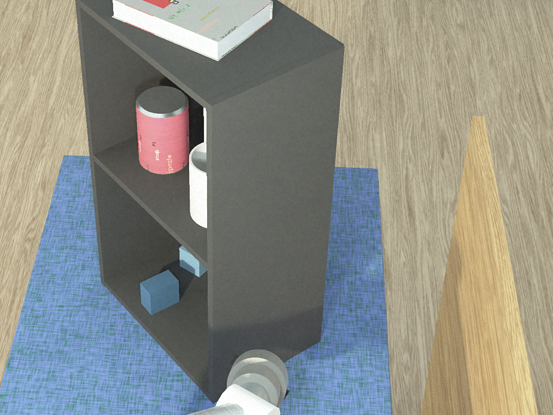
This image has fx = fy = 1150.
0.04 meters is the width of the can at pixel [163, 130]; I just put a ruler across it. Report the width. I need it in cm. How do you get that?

Real size ≈ 4.0 cm (as stated)
So the width is 4.0 cm.
